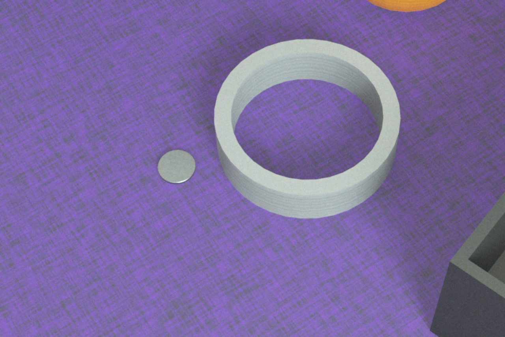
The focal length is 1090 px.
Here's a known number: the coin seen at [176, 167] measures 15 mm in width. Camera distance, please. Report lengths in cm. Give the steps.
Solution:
Actual size = 1.5 cm (from the question)
Edge pixels: (158, 167), (195, 167)
Apparent size = 195 − 158 = 37 px
Distance from the camera = focal length × actual size ÷ apparent size = 1090 × 1.5 ÷ 37 = 44.2 cm
